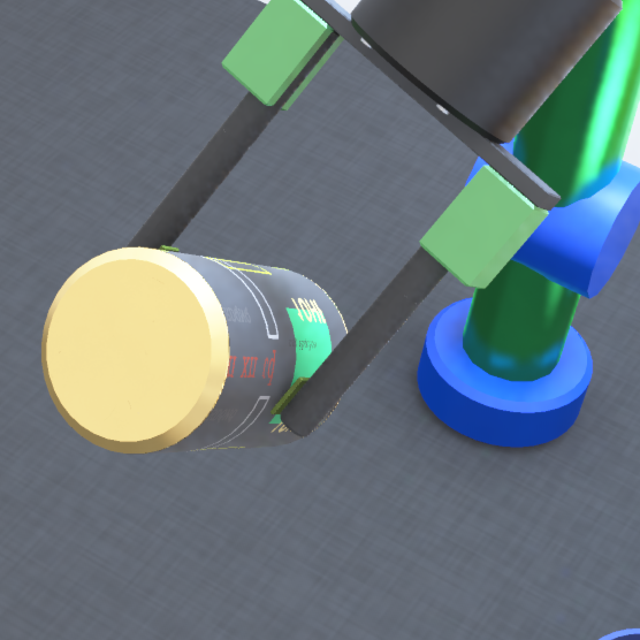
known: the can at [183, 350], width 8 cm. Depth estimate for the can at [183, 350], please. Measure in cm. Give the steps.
Actual size = 8.0 cm (as stated)
Endpoints: (176, 451), (206, 257)
Size in the image = √((206 - 176)² + (451 - 257)²) = 196 px
Focal length ≈ 2130 px
Distance from the camera = focal length × actual size / size in the image = 2130 × 8.0 / 196 = 86.9 cm
